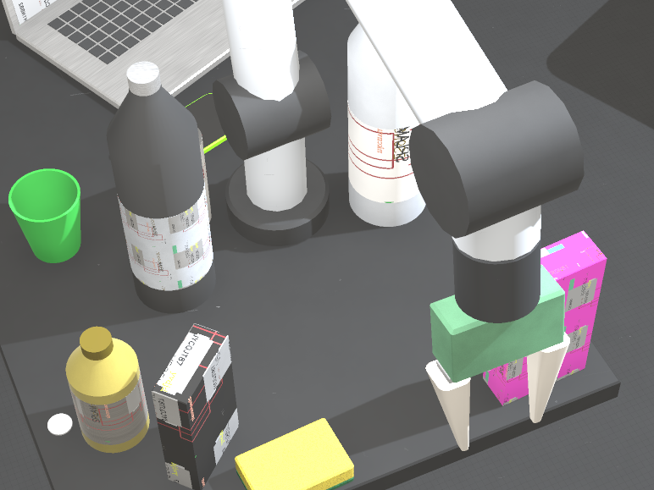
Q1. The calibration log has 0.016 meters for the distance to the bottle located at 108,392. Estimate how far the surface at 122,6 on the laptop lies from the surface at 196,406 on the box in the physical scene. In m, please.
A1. 0.7 meters

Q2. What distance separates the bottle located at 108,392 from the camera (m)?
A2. About 1.4 meters, going by the photo. Is 0.016 meters a typo?

